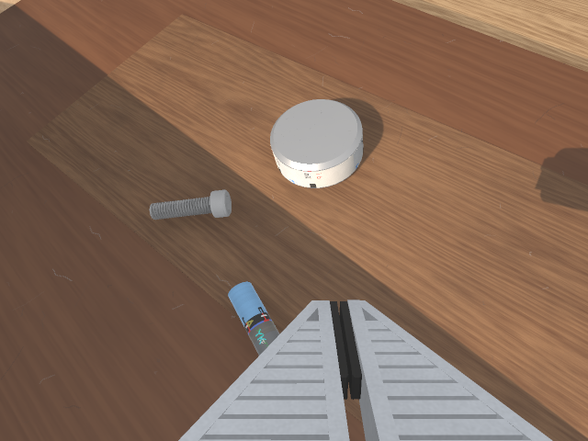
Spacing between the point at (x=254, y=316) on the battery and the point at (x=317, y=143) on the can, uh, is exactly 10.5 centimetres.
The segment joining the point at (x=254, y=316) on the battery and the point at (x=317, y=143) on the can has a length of 10.5 centimetres.
